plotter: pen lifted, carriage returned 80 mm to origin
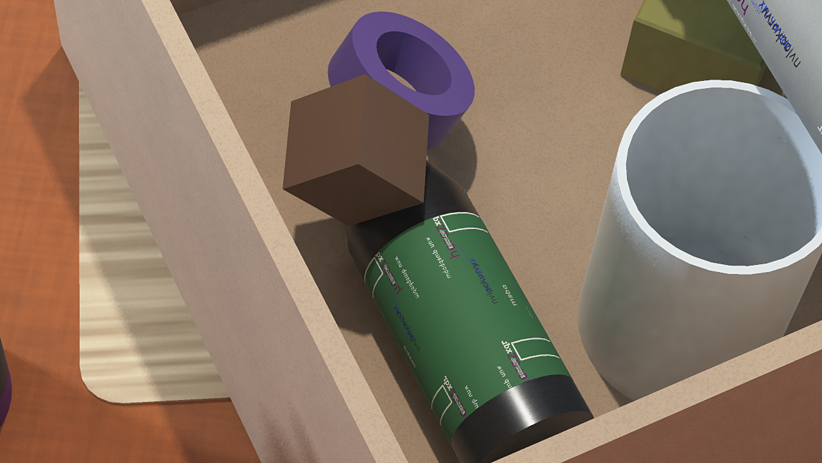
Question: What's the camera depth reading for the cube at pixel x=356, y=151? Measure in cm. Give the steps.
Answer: Physical size ≈ 4.9 cm
Edge pixels: (287, 145), (425, 154)
Apparent size = √((425 - 287)² + (154 - 145)²) = 138 px
Focal length ≈ 2020 px
Distance = focal length · physical size / apparent size = 2020 · 4.9 / 138 = 71.7 cm
